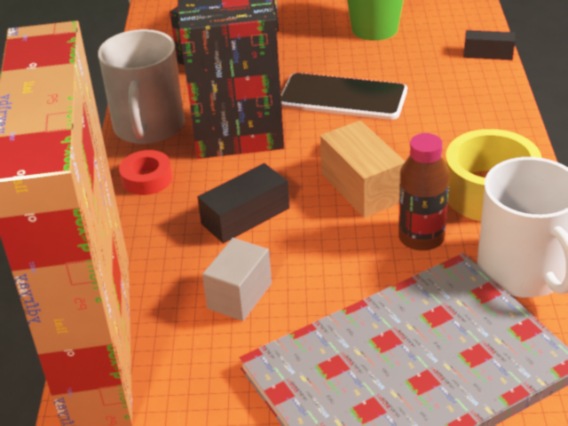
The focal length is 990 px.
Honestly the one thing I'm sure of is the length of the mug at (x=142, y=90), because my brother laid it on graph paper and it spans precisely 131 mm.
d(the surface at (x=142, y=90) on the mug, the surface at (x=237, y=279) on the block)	304 mm.
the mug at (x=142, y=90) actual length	131 mm.
